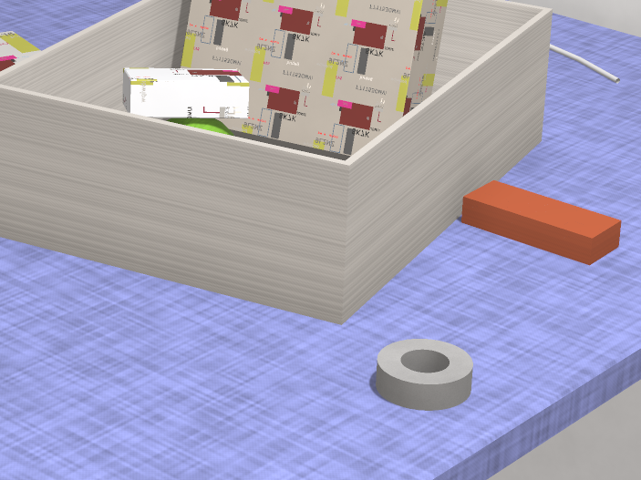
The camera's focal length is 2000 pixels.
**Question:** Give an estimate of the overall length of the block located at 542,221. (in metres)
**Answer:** roughly 0.12 m

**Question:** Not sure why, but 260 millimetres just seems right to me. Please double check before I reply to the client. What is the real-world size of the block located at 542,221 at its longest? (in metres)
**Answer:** roughly 0.12 m

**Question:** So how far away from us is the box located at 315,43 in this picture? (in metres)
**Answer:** roughly 1.63 m

